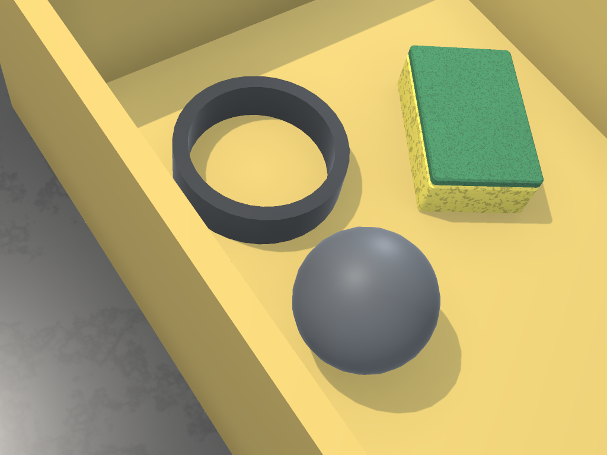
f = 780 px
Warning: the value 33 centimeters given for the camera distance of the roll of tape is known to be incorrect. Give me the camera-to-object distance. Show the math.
Real span ≈ 9.0 cm
Opposite edges: (172, 159), (348, 159)
Span in pixels = 348 - 172 = 176 px
Distance = focal length × real span / span in pixels = 780 × 9.0 / 176 = 39.9 cm
